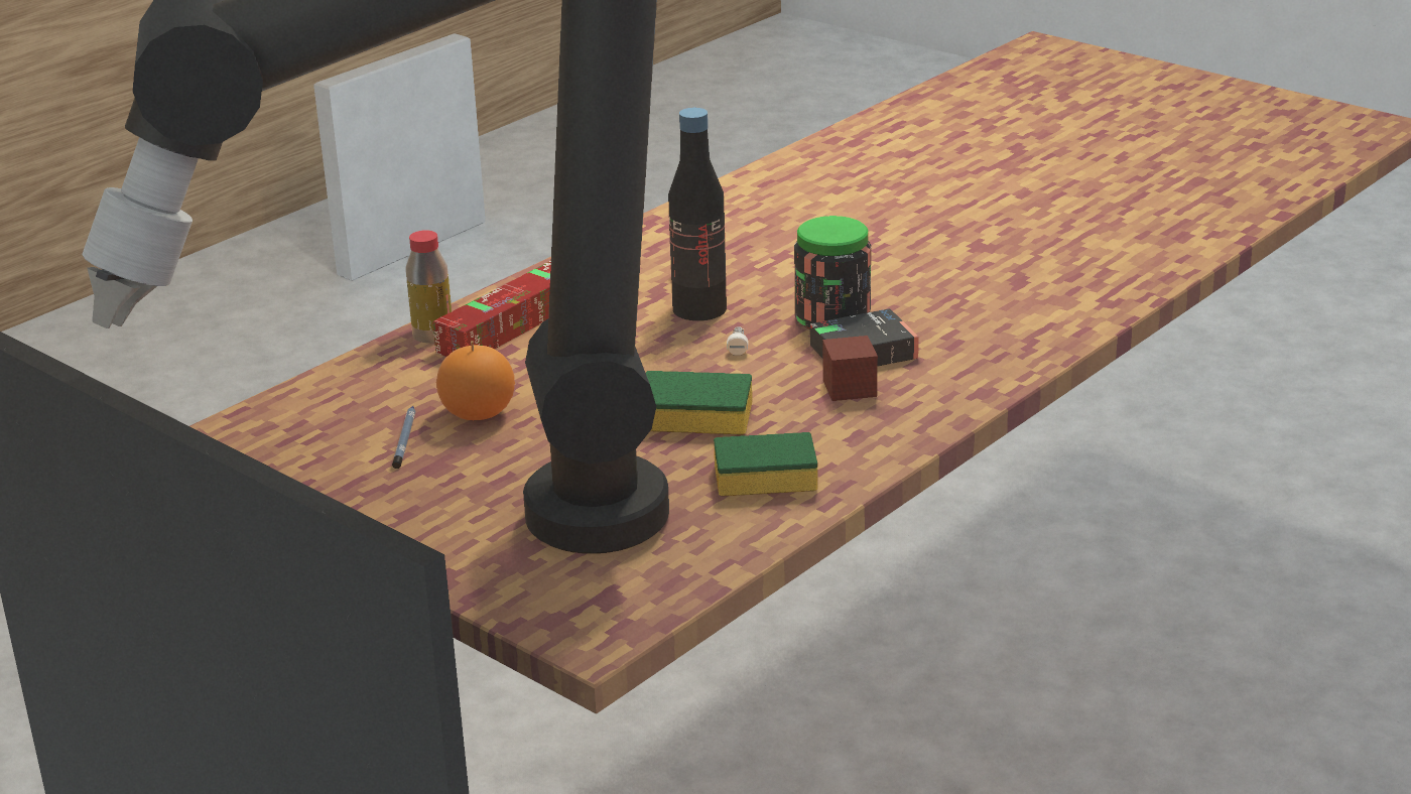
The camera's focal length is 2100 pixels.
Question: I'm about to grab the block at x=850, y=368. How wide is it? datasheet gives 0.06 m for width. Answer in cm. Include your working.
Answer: Real size: about 6.0 cm, as given
There's nothing to calculate: the width is 6.0 cm.
